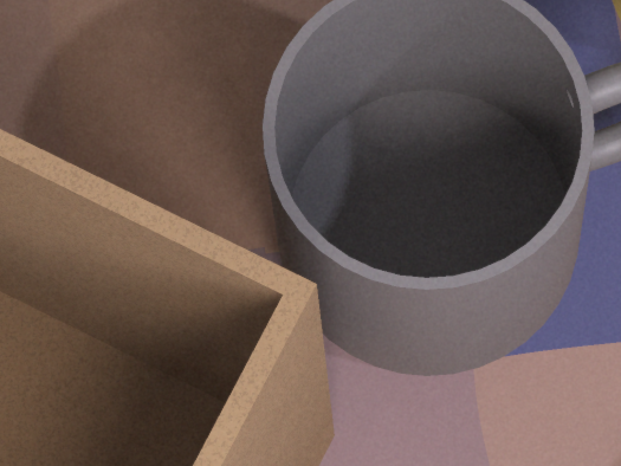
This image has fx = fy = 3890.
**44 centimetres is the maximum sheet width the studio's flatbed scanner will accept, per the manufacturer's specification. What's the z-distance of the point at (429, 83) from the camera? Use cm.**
106.3

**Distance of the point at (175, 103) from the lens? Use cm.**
107.4

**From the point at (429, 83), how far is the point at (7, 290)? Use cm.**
12.8

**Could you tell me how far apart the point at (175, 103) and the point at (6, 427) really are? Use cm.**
10.2

